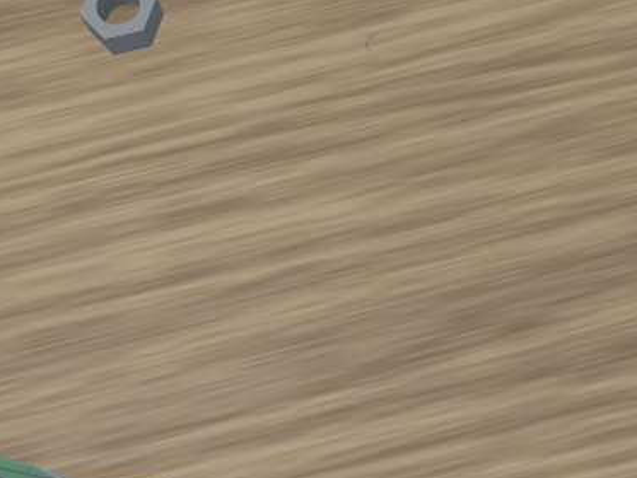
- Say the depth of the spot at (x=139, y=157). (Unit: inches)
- 9.9 in
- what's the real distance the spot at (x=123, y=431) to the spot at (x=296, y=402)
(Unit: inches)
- 1.5 in
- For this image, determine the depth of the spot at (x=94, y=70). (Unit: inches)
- 10.1 in
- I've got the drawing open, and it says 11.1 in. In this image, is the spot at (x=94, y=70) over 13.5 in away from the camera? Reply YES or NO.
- NO
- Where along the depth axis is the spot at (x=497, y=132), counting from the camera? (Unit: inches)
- 10.5 in
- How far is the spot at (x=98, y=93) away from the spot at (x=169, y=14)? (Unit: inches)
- 1.1 in
